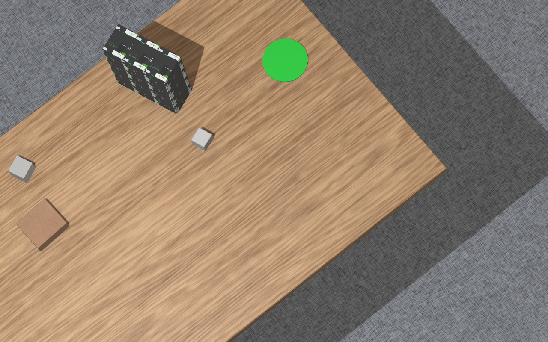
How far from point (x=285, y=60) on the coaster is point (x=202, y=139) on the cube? about 0.25 m
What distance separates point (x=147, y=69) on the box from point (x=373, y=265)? about 1.23 m
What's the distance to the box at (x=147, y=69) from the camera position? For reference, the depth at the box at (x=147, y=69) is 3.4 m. 3.4 m
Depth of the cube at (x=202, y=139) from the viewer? about 3.53 m
